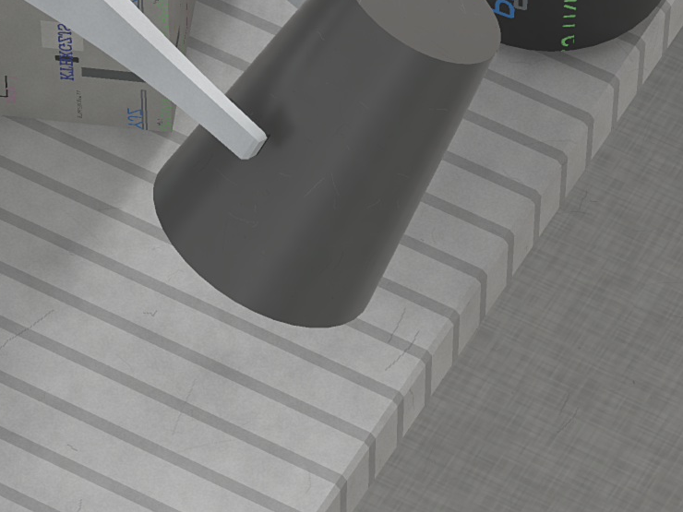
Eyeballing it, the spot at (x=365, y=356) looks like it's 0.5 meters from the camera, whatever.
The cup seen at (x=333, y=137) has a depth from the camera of 1.5 meters.
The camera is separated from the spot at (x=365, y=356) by 1.8 meters.
